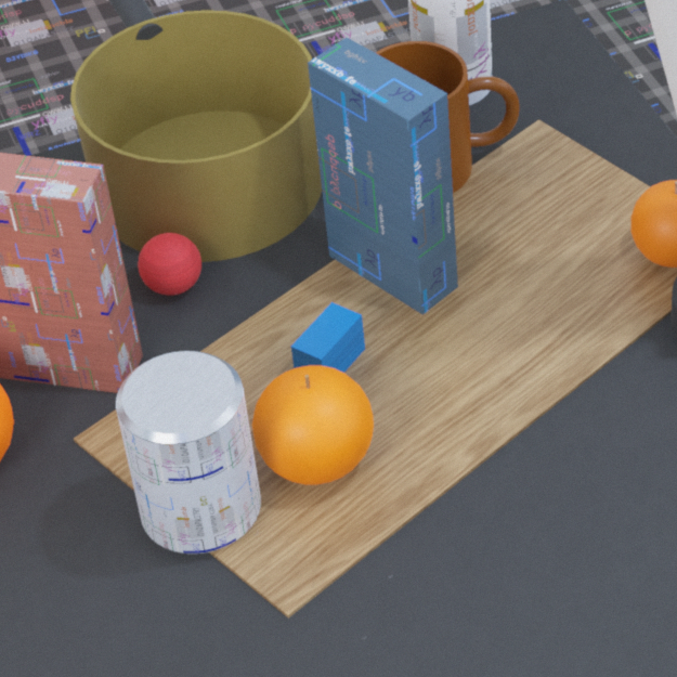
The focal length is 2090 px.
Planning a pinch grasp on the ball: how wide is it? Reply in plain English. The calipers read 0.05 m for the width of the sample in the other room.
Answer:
The ball measures 0.04 m across.
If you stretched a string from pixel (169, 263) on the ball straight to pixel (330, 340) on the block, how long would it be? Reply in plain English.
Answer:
Straight-line distance, pixel (169, 263) on the ball to pixel (330, 340) on the block: 0.14 m.
